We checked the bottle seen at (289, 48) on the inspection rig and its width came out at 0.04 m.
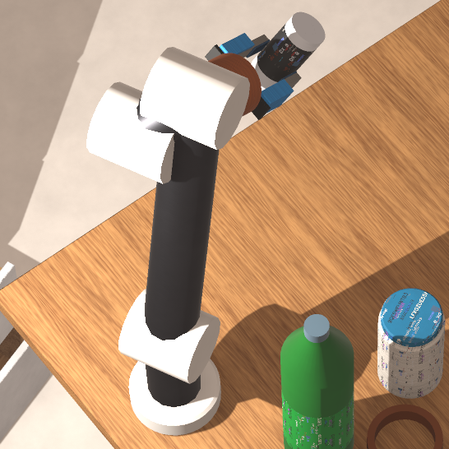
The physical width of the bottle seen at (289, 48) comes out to 0.04 m.
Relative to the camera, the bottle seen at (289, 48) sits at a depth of 3.41 m.
